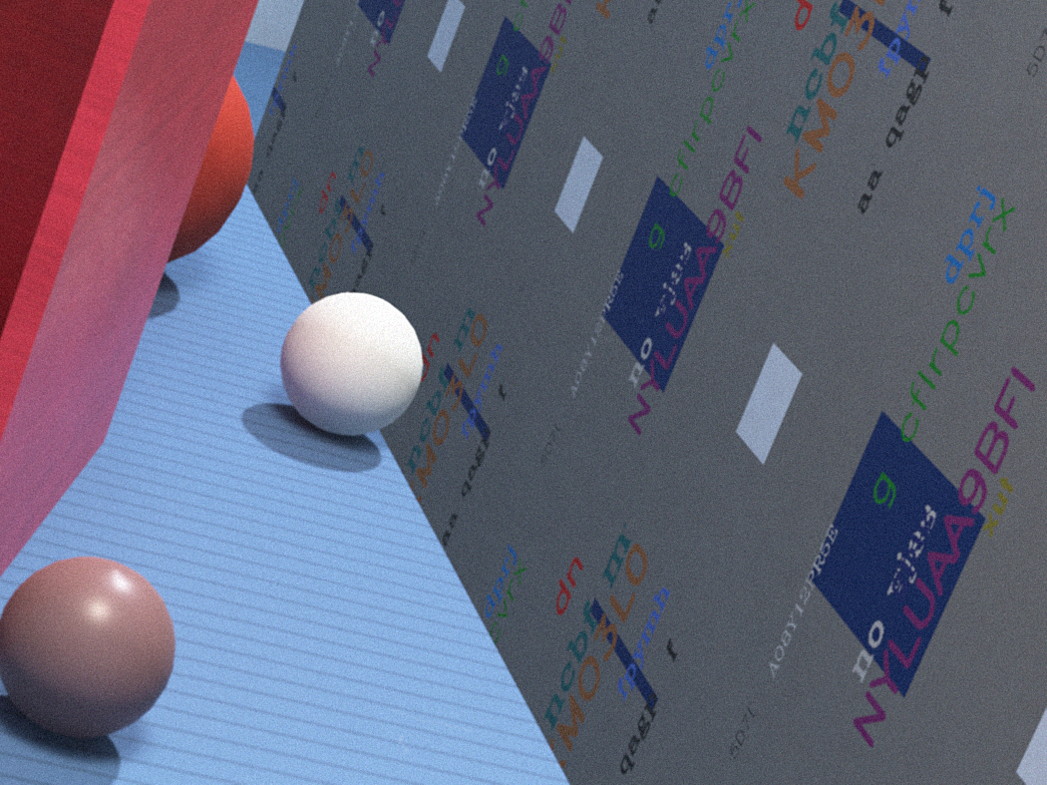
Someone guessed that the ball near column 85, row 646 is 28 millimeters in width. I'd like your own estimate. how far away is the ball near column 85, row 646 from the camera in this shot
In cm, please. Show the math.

Real size ≈ 3.5 cm
Opposite edges: (5, 687), (166, 606)
Apparent size = √((166 − 5)² + (687 − 606)²) = 180 px
Focal length ≈ 2940 px
Depth = focal length × real size / apparent size = 2940 × 3.5 / 180 = 57.2 cm
